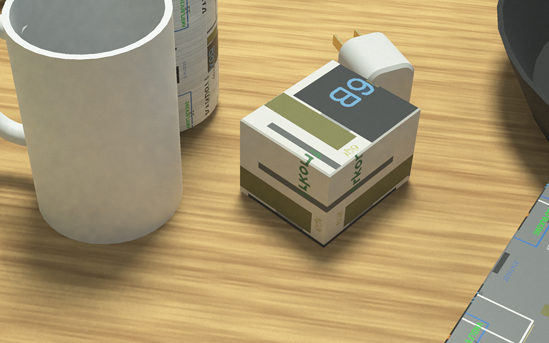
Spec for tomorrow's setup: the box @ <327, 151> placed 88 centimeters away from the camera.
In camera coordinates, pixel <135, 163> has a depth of 41.9 centimeters.
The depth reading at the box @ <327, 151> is 42.7 centimeters.
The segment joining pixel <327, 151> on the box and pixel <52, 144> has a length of 11.8 centimeters.
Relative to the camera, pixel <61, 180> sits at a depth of 42.2 centimeters.
